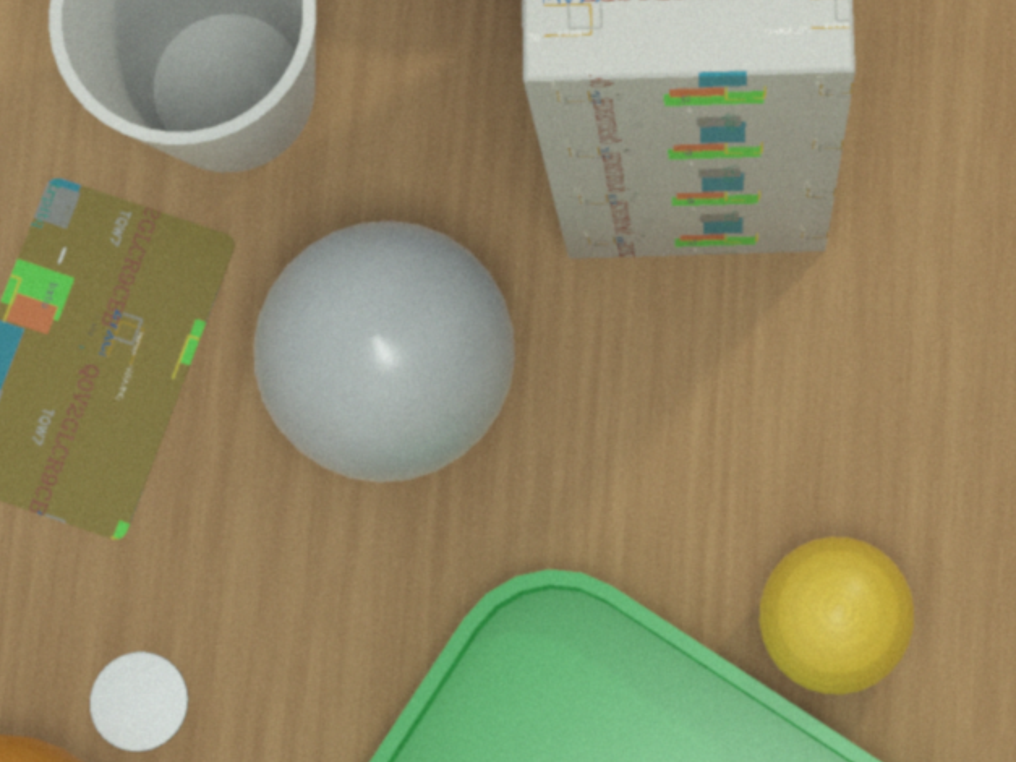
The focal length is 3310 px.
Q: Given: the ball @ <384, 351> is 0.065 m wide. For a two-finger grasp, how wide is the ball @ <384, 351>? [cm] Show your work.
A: Physical size ~ 6.5 cm, as given
So the width is 6.5 cm.
